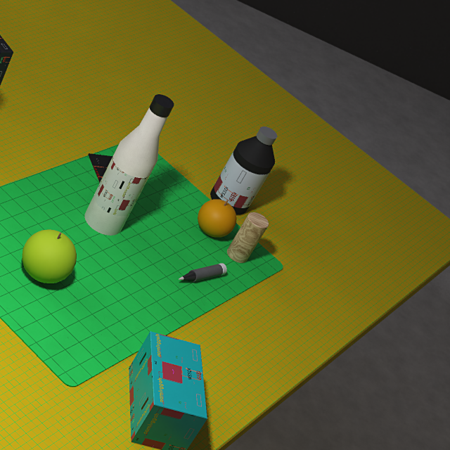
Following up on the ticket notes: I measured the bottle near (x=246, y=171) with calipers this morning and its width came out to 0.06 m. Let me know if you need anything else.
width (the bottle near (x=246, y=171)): 0.06 m
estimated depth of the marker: 1.64 m
